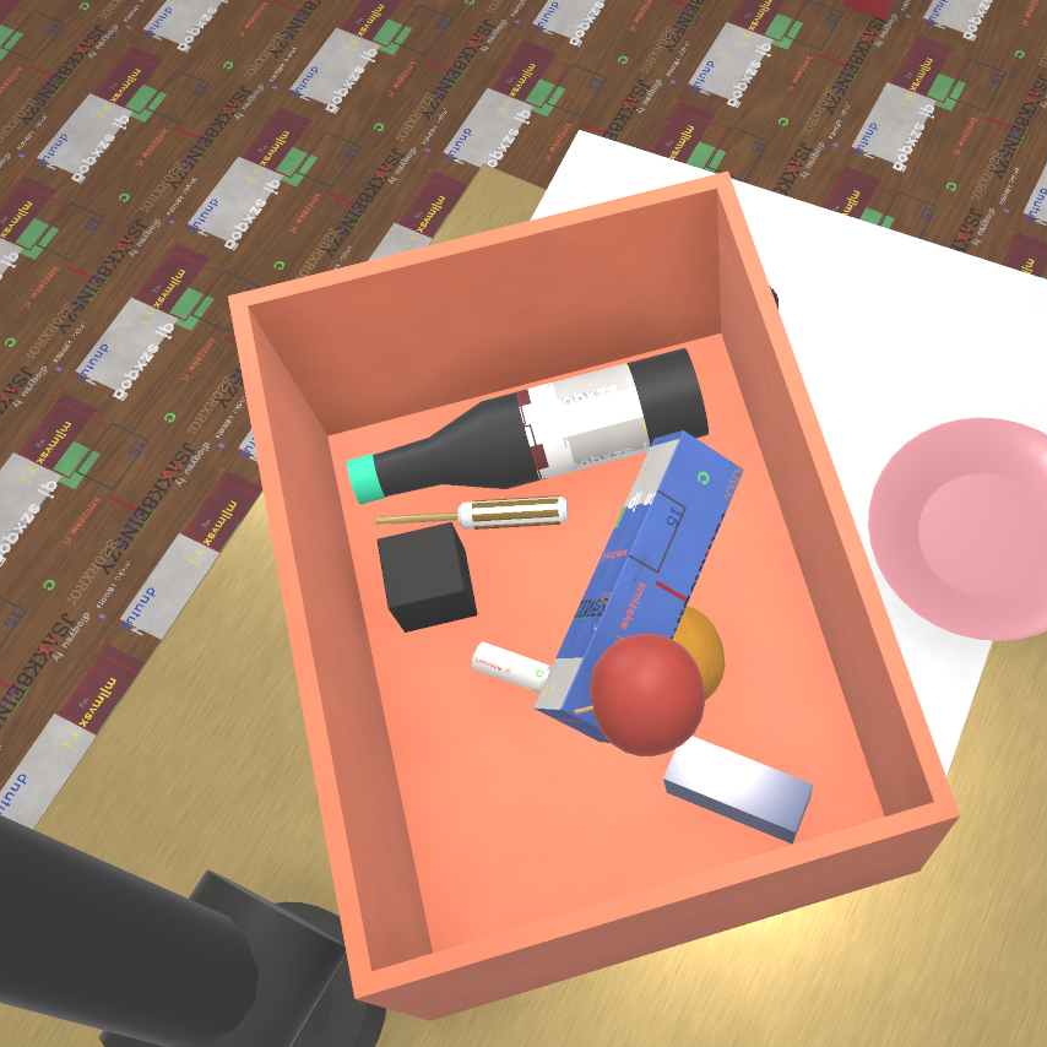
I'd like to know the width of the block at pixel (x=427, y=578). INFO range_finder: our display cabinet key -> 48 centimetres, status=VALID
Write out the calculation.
Distance ≈ 86.1 cm
Opposite edges: (385, 587), (468, 568)
Apparent size = sqrt((468 - 385)^2 + (587 - 568)^2) = 85 px
Focal length ≈ 1390 px
Actual size = distance * apparent size / focal length = 86.1 * 85 / 1390 = 5.3 cm
